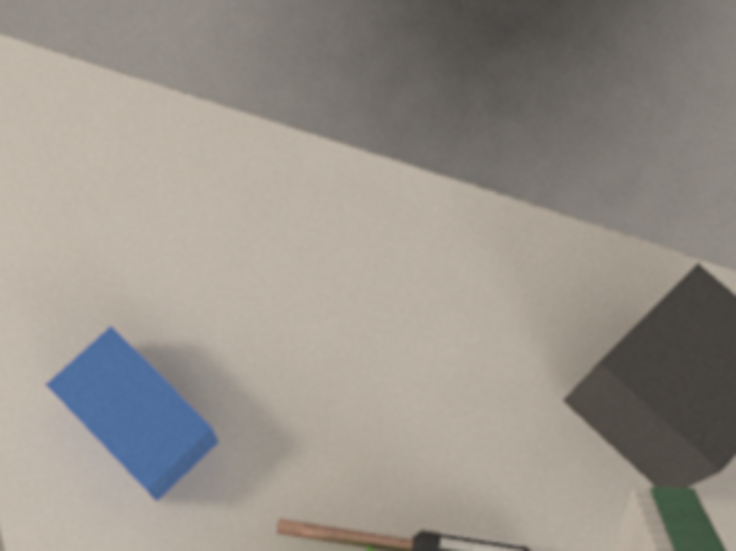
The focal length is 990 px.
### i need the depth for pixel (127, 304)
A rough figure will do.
Around 40 cm

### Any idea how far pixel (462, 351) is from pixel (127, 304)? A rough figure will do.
Around 14 cm

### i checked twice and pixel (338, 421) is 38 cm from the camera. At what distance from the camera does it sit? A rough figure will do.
38 cm

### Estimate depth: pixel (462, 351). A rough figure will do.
Around 39 cm

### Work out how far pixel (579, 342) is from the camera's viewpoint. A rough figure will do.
Around 40 cm

